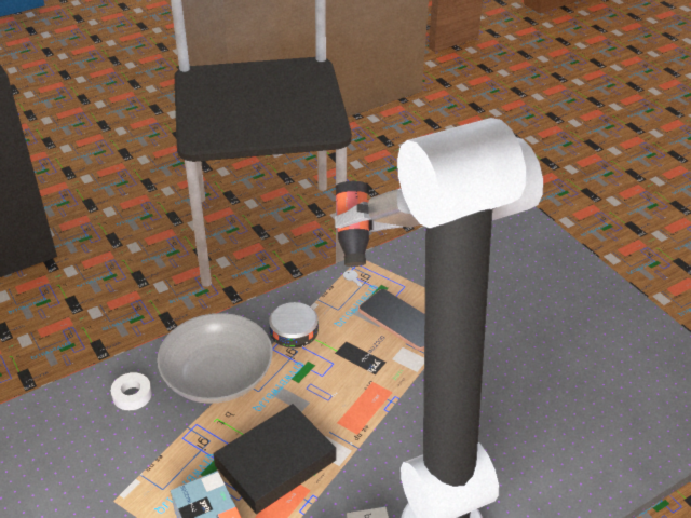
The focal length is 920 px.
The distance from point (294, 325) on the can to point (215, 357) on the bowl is 14.5 cm.
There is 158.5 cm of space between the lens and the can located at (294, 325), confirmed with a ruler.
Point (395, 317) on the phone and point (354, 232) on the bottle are 40.3 cm apart.
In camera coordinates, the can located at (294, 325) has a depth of 158.5 cm.
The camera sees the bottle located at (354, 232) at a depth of 126.8 cm.
